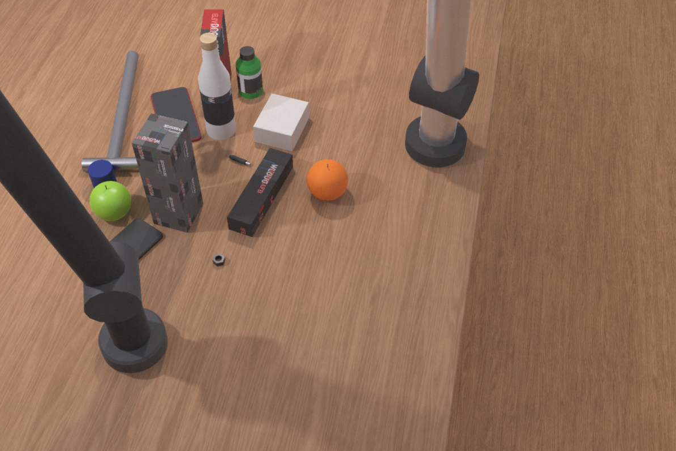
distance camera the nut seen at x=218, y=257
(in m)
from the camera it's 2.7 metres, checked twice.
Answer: Depth: 2.7 metres.
